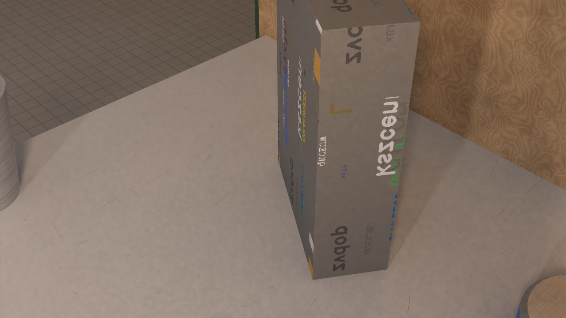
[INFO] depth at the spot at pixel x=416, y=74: 680 millimetres.
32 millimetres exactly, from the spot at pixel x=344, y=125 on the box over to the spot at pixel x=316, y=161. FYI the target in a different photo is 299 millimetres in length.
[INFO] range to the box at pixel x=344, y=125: 434 millimetres.
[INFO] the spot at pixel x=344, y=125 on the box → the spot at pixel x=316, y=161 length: 32 millimetres.
